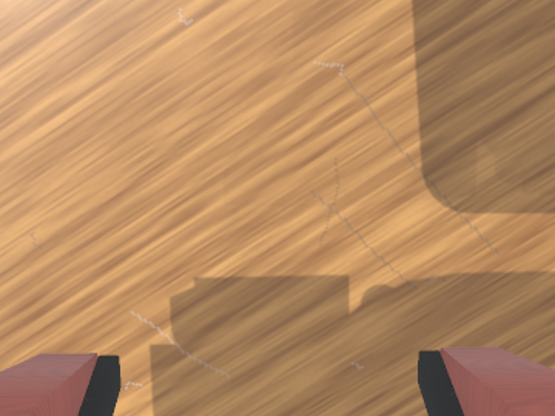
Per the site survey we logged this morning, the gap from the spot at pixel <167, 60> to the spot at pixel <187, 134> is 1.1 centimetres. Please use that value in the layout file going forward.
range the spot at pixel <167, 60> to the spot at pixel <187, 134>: 1.1 centimetres
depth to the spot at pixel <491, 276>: 14.9 centimetres
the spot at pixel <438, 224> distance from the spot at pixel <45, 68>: 6.1 centimetres
